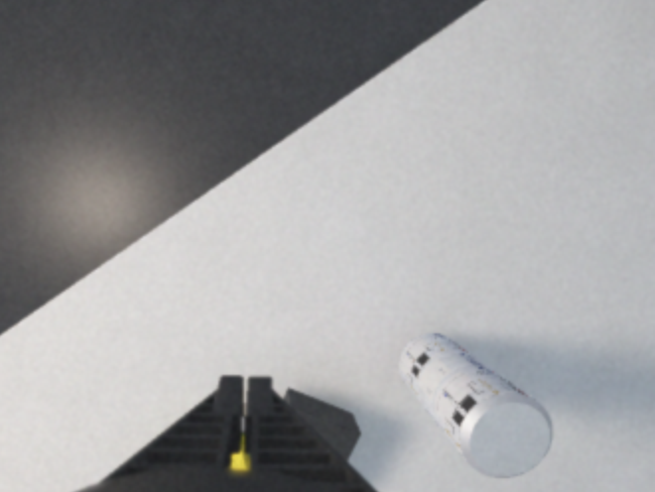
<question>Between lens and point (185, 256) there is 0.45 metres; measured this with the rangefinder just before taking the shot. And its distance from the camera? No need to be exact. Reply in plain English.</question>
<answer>Using the given value, 0.45 metres.</answer>
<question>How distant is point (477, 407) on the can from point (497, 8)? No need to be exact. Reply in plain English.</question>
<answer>It comes to 0.35 metres.</answer>
